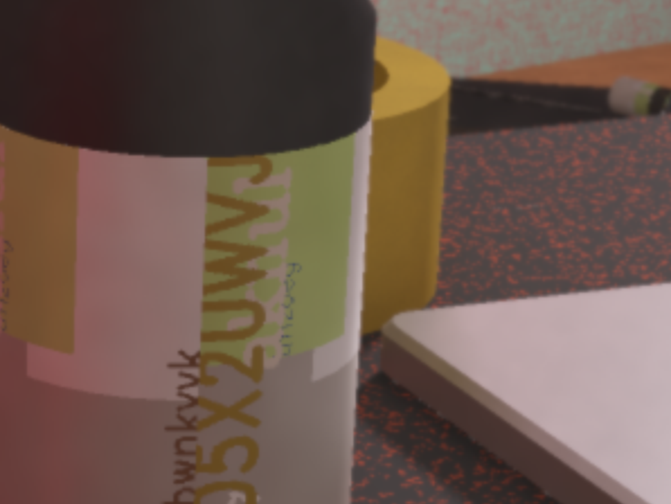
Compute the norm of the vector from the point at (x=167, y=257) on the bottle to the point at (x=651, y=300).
Approx. 21.9 cm
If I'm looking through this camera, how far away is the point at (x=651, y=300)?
Approx. 61.8 cm
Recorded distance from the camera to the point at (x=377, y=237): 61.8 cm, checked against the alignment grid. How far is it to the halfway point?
30.9 cm
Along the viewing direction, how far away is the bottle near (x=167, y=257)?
Approx. 41.9 cm
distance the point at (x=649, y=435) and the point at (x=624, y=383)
Approx. 2.7 cm
